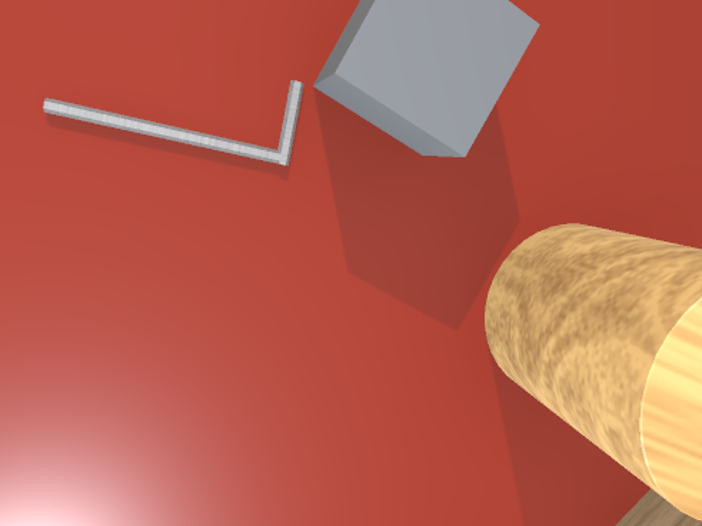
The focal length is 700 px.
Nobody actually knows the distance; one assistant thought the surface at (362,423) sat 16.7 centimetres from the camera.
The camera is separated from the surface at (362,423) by 22.1 centimetres.
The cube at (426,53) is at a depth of 16.8 centimetres.
